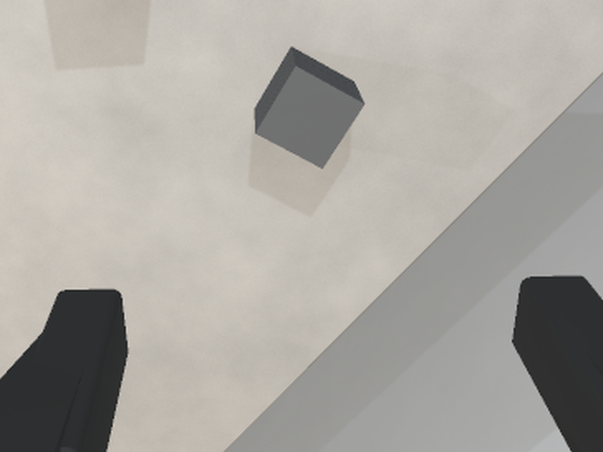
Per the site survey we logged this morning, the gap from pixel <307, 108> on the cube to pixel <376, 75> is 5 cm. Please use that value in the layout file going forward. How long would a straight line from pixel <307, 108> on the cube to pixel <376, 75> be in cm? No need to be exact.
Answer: 5 cm
